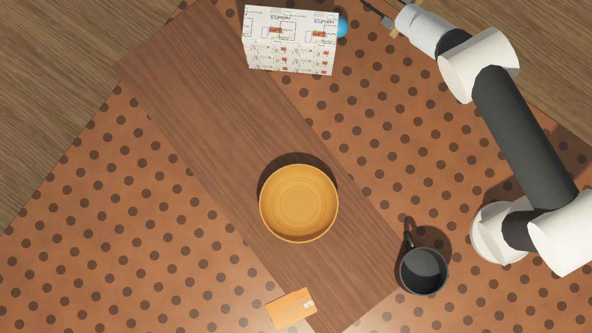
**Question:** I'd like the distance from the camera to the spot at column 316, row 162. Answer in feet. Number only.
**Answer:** 5.5

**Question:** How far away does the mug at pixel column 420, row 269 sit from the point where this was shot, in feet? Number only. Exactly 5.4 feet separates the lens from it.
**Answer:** 5.4

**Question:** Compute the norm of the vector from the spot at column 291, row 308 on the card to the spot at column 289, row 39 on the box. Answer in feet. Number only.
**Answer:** 1.7

